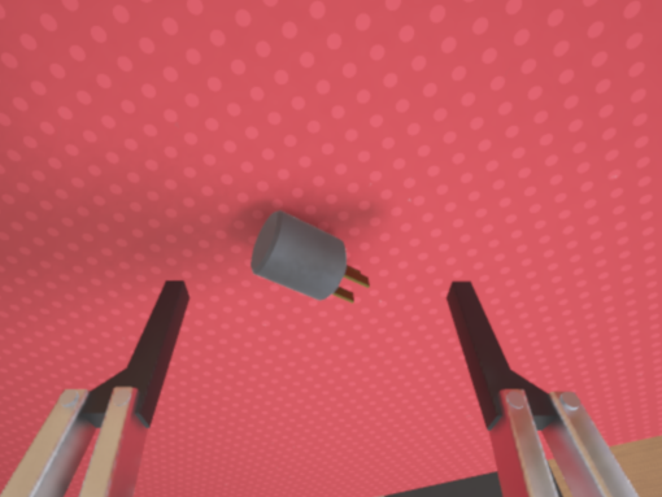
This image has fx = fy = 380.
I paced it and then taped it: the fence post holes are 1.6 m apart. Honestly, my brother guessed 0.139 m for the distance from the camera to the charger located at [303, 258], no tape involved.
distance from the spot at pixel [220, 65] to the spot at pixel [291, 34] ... 0.029 m.
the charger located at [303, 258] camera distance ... 0.165 m.
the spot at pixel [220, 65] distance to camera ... 0.14 m.
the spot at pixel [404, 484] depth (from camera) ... 0.428 m.
